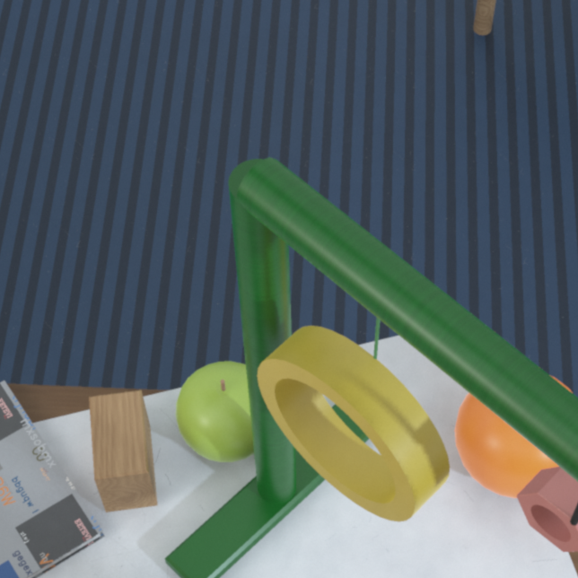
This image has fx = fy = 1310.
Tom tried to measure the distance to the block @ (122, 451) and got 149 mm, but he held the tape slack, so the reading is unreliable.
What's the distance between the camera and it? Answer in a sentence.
The block @ (122, 451) is at a depth of 777 mm.
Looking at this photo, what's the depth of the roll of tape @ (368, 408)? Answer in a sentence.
Along the camera's viewing axis, the roll of tape @ (368, 408) is 560 mm out.
